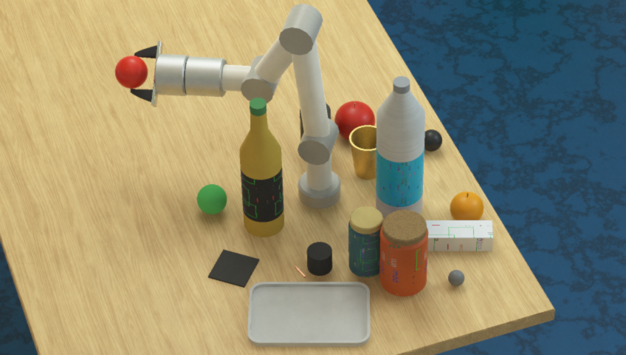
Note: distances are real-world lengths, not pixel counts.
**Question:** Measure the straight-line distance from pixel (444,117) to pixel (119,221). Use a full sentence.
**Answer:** In the real scene, pixel (444,117) and pixel (119,221) are separated by 1.65 m, point to point.

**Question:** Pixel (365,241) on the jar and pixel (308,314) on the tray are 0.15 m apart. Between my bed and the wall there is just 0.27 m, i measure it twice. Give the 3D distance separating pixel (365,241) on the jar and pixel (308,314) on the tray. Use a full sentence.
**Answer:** The Euclidean distance from pixel (365,241) on the jar to pixel (308,314) on the tray measures 0.15 m.

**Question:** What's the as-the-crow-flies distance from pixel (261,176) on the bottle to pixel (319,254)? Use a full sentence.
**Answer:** In the real scene, pixel (261,176) on the bottle and pixel (319,254) are separated by 0.16 m, point to point.

